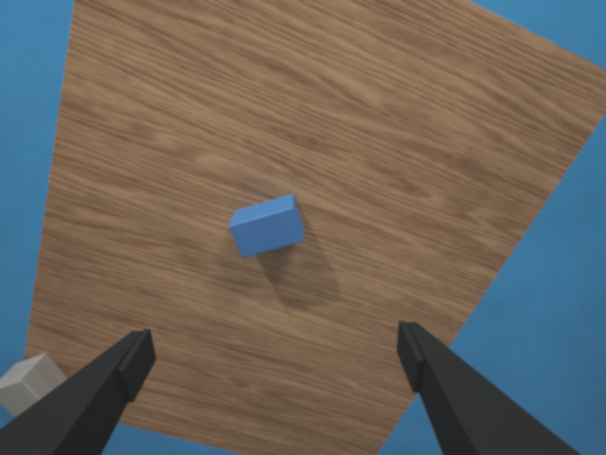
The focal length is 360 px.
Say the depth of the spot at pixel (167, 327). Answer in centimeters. Approximately 28.2 centimeters.
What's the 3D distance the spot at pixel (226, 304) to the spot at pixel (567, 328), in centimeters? Approximately 27.7 centimeters.
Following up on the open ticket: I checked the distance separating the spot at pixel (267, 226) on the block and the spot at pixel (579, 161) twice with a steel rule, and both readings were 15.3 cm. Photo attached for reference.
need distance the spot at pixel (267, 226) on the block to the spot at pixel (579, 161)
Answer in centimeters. 15.3 centimeters.
